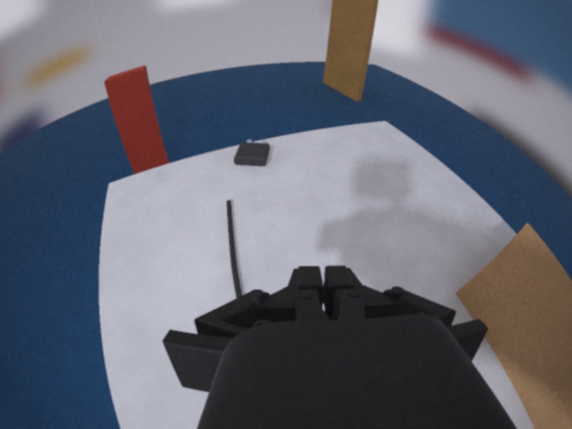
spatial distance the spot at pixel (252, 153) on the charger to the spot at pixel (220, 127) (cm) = 197.4
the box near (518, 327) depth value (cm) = 12.1
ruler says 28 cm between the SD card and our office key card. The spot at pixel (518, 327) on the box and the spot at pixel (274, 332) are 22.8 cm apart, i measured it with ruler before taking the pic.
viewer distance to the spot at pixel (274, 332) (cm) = 3.9
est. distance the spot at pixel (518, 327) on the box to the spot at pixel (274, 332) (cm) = 22.8
